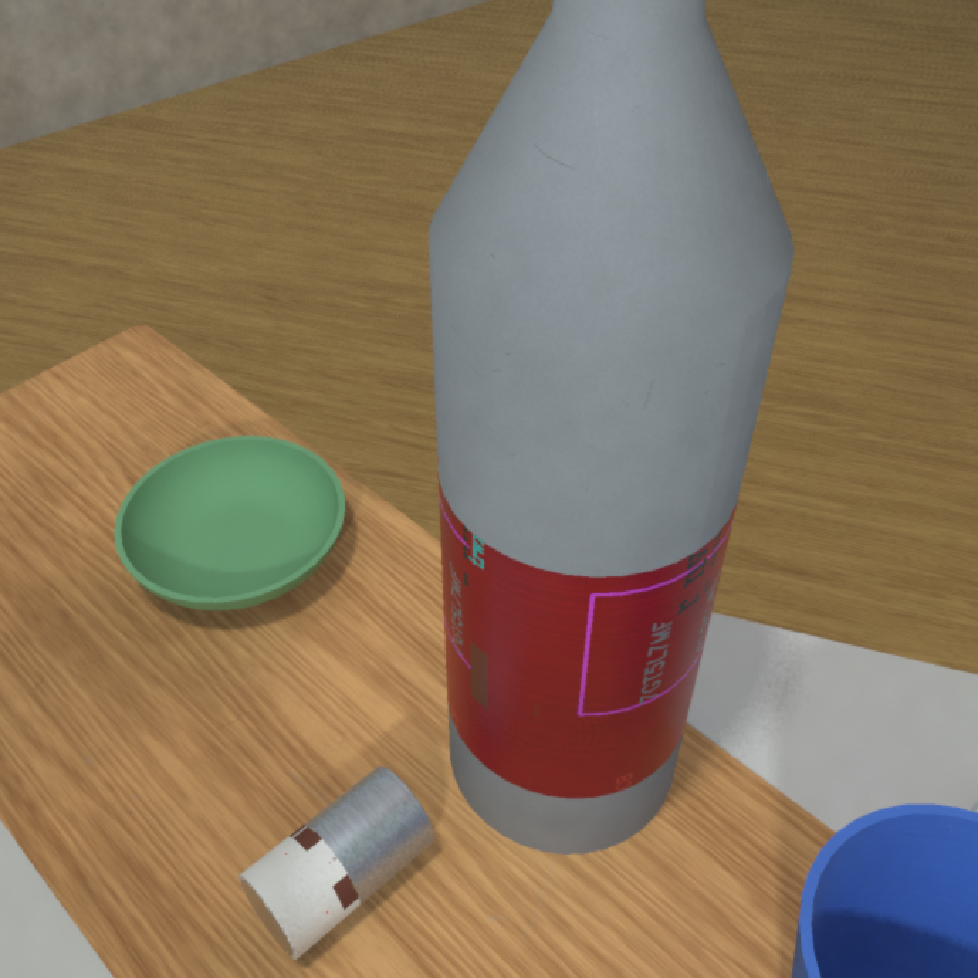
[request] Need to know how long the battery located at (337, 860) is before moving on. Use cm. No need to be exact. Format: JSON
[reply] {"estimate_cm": 6}
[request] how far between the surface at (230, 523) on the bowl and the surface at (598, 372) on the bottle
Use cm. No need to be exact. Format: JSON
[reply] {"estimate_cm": 31}
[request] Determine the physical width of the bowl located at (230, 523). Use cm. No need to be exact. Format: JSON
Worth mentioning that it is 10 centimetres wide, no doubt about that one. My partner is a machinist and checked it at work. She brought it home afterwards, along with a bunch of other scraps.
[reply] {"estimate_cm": 10}
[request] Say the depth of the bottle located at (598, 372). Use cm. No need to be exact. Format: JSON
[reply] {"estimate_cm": 22}
